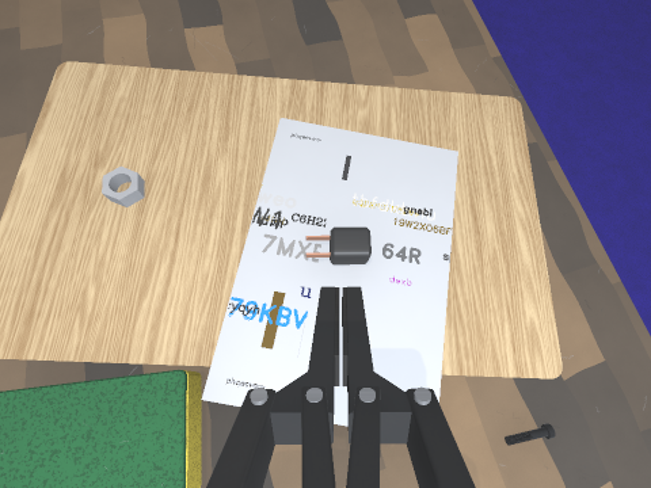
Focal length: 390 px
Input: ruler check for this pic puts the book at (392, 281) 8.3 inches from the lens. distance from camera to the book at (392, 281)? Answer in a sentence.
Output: The depth of the book at (392, 281) is 8.3 inches.
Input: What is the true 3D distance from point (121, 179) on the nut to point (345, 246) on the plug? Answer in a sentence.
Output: In the real scene, point (121, 179) on the nut and point (345, 246) on the plug are separated by 5.6 inches, point to point.
